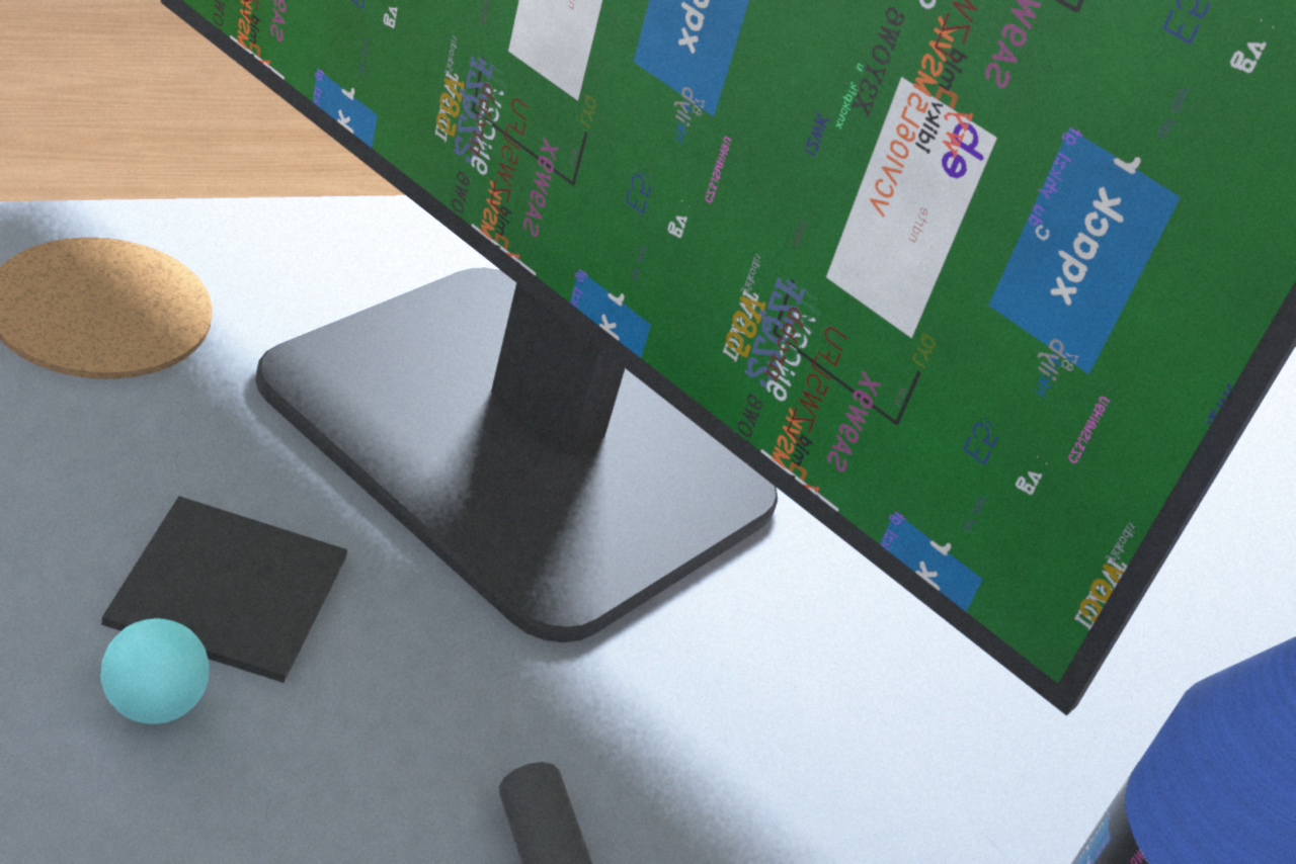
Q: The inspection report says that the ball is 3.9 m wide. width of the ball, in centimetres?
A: 3.9 m can't be right. It looks like about 3.9 centimetres.
